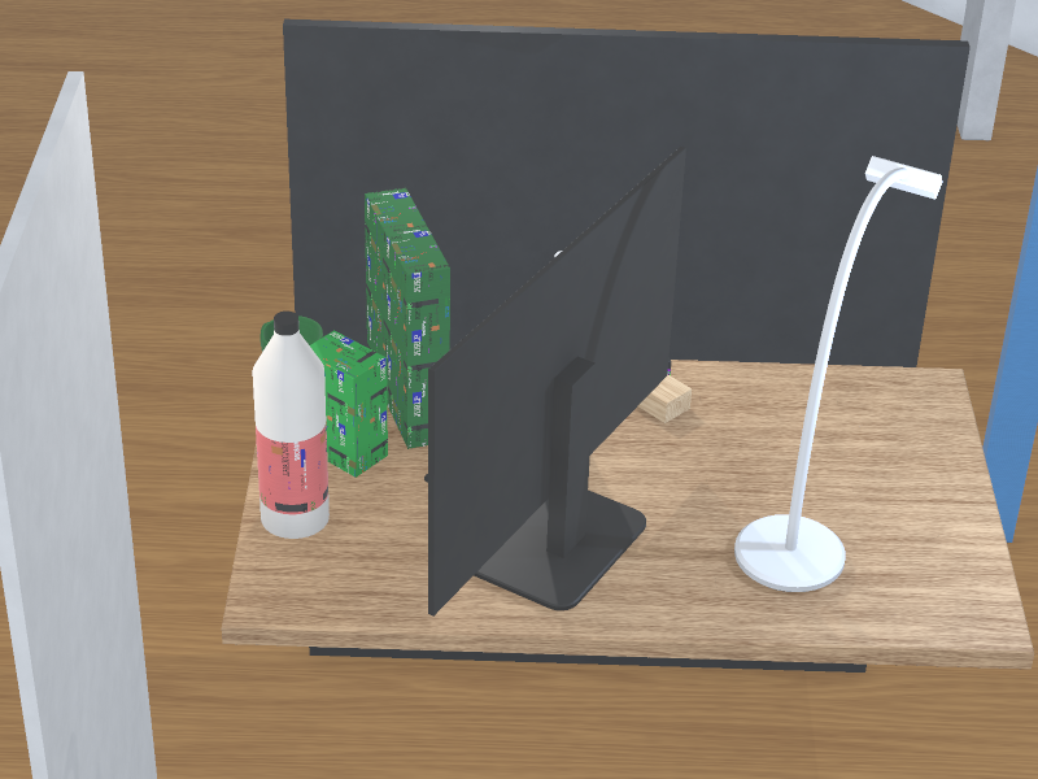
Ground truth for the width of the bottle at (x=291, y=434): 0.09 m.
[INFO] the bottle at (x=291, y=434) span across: 0.09 m
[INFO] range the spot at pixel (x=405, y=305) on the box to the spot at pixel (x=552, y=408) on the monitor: 0.3 m
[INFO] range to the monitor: 2.72 m
